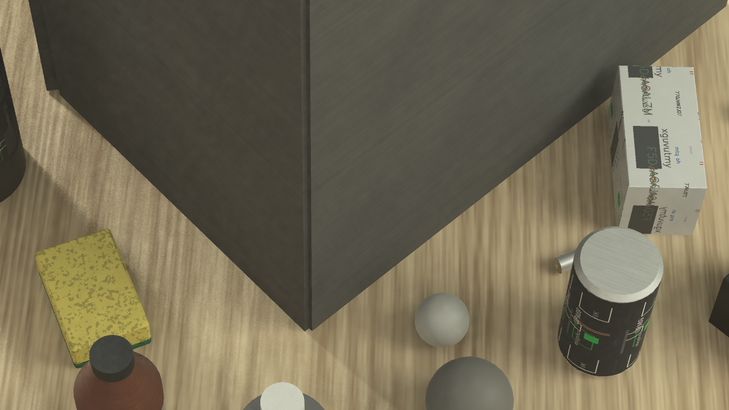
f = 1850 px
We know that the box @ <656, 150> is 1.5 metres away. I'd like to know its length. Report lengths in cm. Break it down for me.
Depth = 150.0 cm (from the question)
Edges: (650, 66), (663, 234)
Size in the image = √((663 - 650)² + (234 - 66)²) = 169 px
Actual size = depth · size in the image / focal length = 150.0 · 169 / 1850 = 13.7 cm
